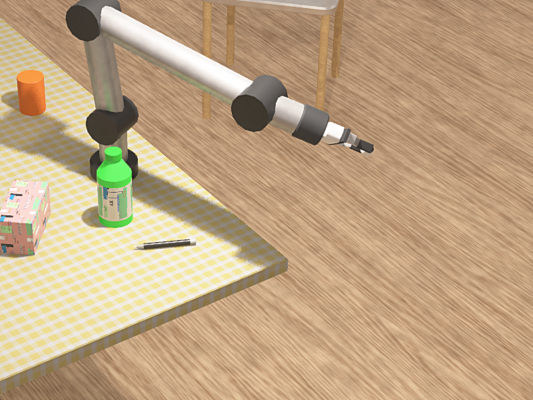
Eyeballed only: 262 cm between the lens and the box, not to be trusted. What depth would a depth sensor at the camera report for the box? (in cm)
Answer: 230 cm.
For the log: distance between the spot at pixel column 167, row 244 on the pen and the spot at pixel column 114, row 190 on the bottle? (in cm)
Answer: I'd say 13 cm.
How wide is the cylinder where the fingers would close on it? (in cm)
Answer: I'd say 5 cm.
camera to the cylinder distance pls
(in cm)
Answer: It's about 268 cm away.
